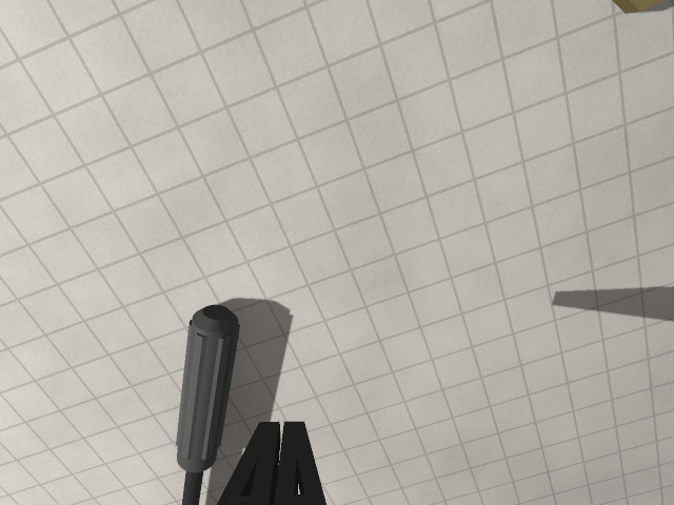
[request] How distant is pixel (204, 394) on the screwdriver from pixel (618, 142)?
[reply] 15.7 cm
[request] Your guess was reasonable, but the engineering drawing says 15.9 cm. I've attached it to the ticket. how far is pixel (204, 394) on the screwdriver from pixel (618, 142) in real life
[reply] 15.9 cm
